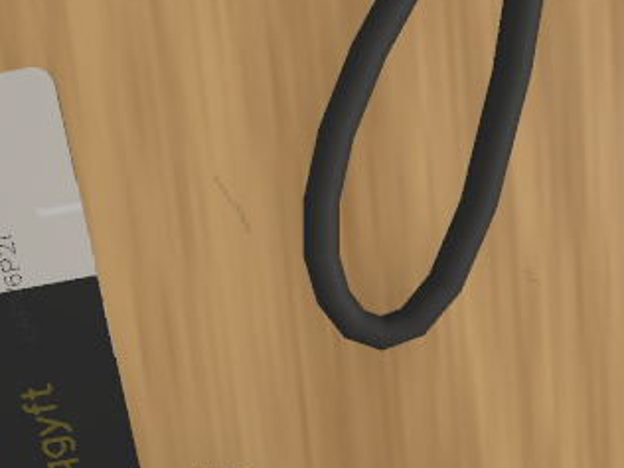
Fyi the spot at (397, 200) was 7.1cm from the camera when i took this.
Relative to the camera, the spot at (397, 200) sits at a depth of 7.1cm.
